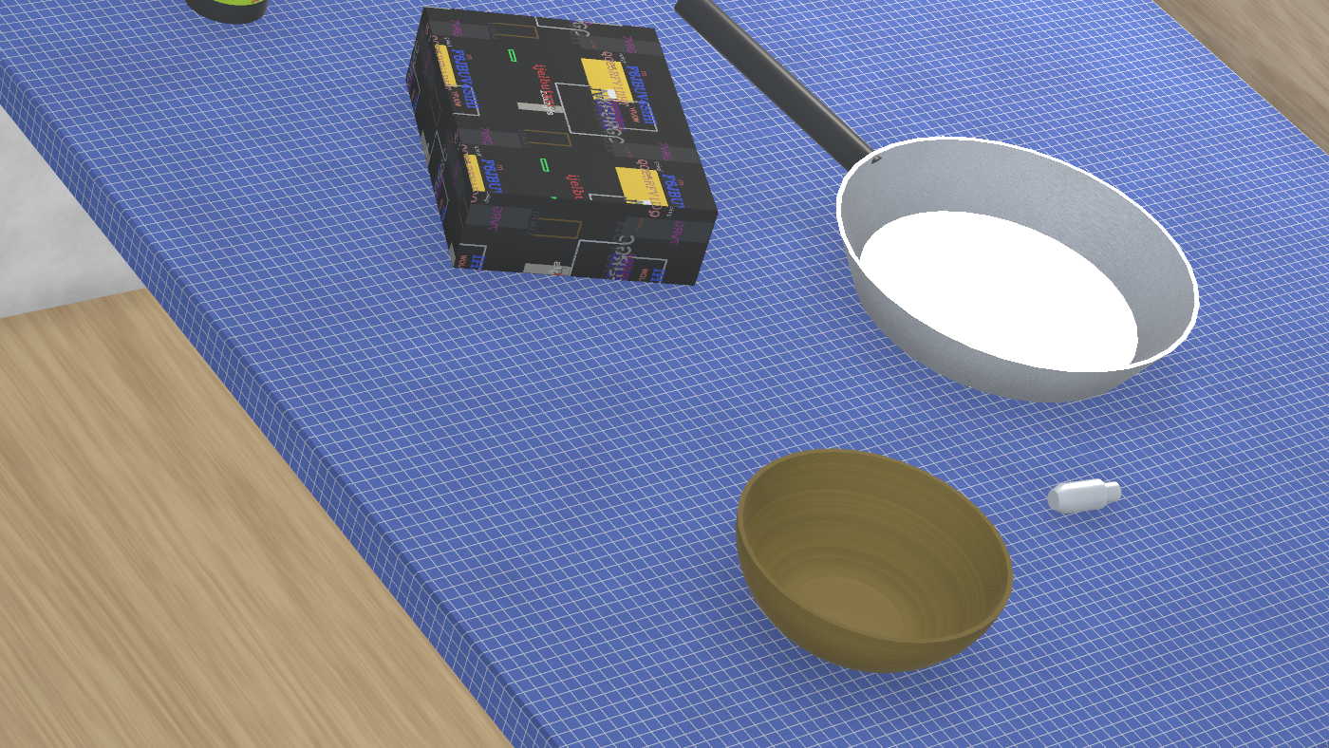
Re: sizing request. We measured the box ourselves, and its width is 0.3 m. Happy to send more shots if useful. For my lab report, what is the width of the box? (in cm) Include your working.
Physical span ~ 30.0 cm, as given
So the width is 30.0 cm.
